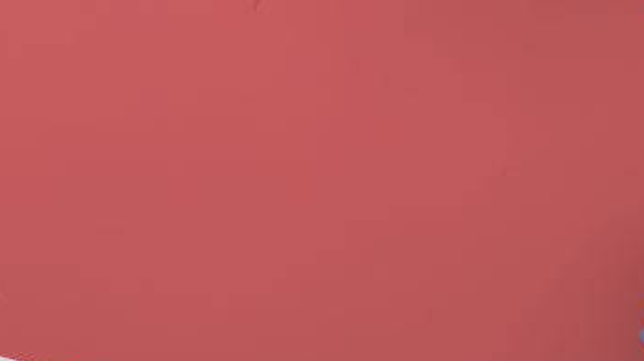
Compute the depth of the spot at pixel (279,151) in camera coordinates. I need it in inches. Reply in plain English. The camera is separated from the spot at pixel (279,151) by 5.2 in.
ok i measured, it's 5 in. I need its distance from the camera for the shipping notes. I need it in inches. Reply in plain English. The spot at pixel (279,151) sits 5 in from the camera.
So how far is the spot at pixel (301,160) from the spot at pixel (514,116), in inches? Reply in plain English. The spot at pixel (301,160) and the spot at pixel (514,116) are 1.4 in apart.
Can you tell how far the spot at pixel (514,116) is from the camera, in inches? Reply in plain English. Along the camera's viewing axis, the spot at pixel (514,116) is 5.3 in out.
